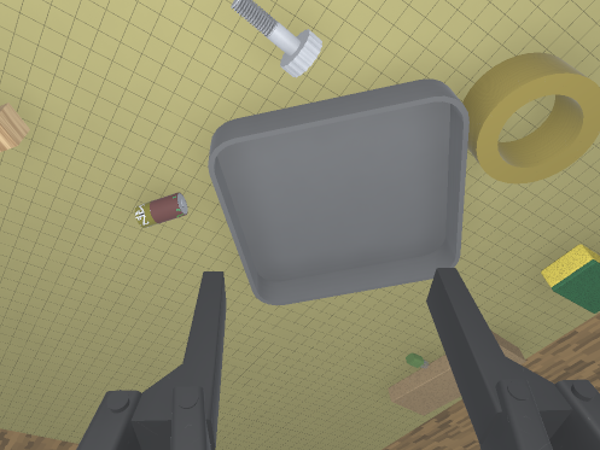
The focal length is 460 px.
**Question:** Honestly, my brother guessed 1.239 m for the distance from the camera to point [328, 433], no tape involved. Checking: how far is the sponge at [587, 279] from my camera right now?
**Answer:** Approximately 0.595 m.

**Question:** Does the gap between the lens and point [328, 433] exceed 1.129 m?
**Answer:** no

